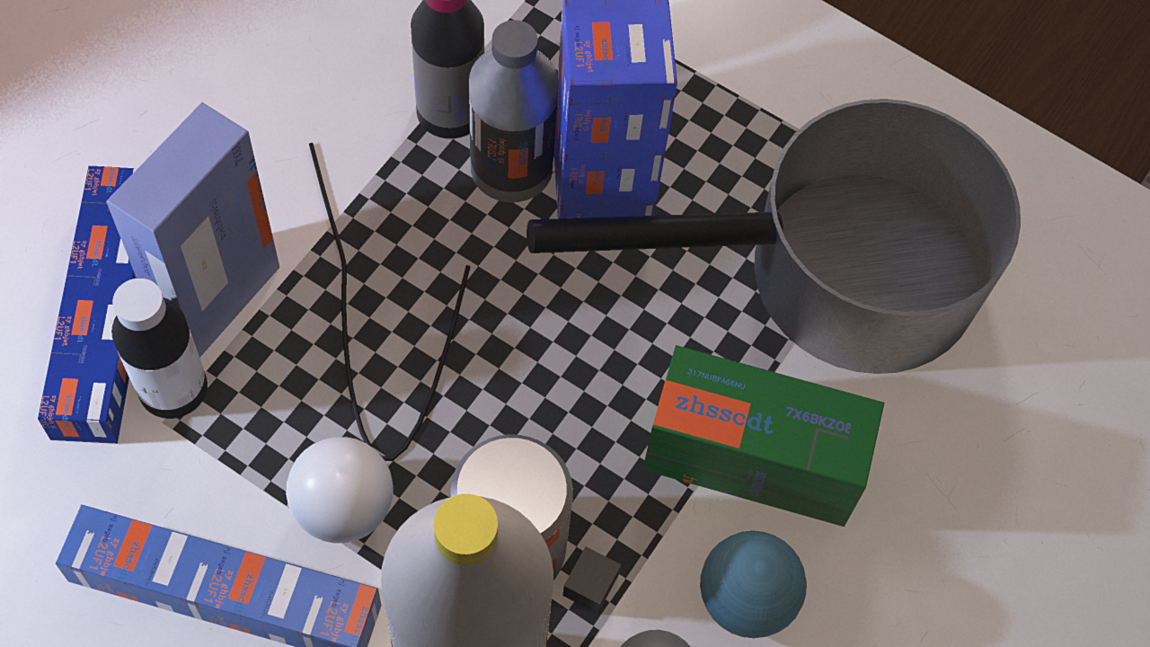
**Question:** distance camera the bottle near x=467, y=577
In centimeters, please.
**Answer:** roughly 79.9 centimeters

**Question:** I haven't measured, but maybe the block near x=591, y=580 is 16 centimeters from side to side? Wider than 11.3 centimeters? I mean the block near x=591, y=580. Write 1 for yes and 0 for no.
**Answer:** 0

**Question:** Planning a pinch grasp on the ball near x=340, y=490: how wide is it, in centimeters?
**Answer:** roughly 6.7 centimeters

